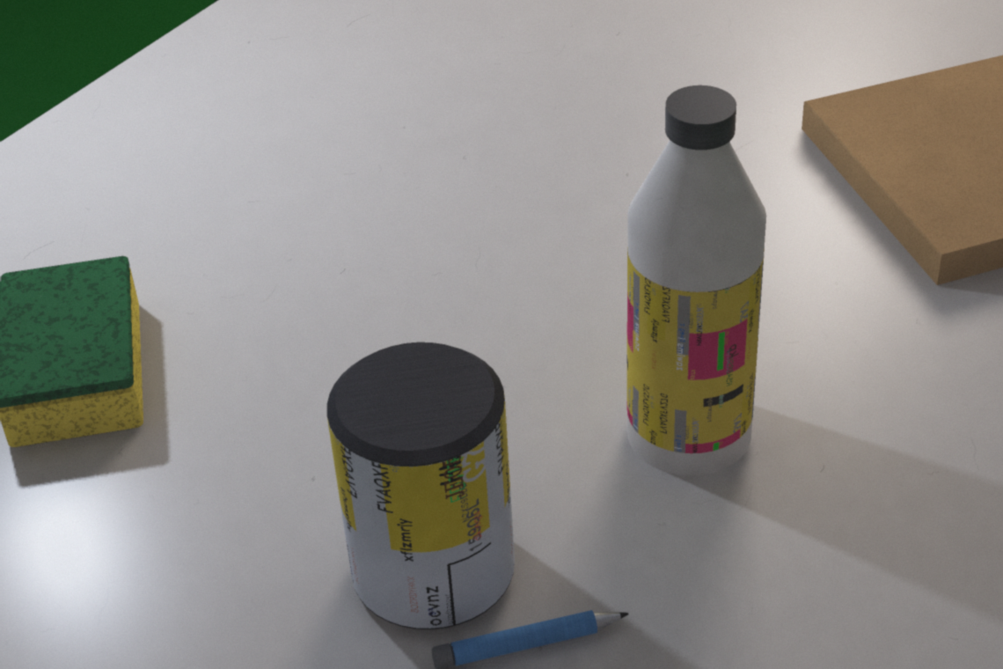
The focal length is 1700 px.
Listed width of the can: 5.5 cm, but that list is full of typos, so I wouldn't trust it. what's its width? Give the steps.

Depth: about 71.6 cm
Edge pixels: (338, 492), (509, 478)
Span in pixels = sqrt((509 - 338)^2 + (492 - 478)^2) = 172 px
Physical span = depth * span in pixels / focal length = 71.6 * 172 / 1700 = 7.2 cm
